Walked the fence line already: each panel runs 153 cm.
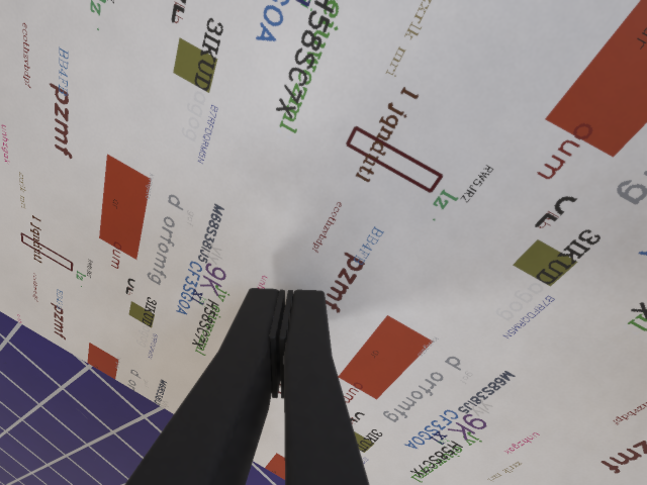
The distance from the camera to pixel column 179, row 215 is 12 cm.
